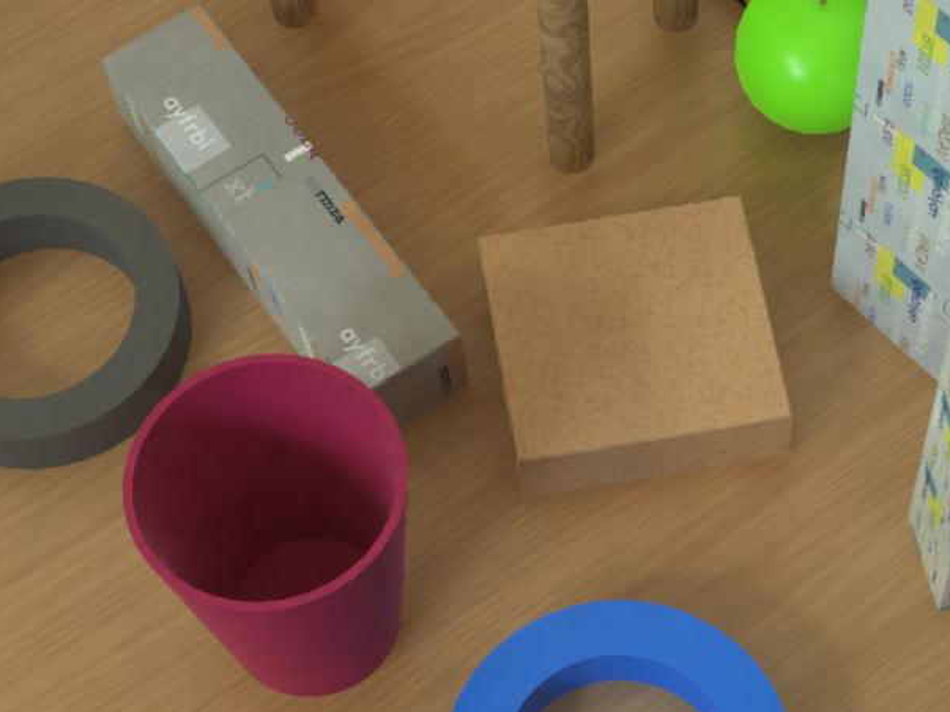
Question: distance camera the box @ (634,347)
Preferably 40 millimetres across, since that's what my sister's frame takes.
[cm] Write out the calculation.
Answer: True span ≈ 9.6 cm
Edge pixels: (499, 368), (770, 323)
Apparent span = sqrt((770 - 499)^2 + (368 - 323)^2) = 275 px
Focal length ≈ 2330 px
Distance from the camera = focal length * true span / apparent span = 2330 * 9.6 / 275 = 81.3 cm
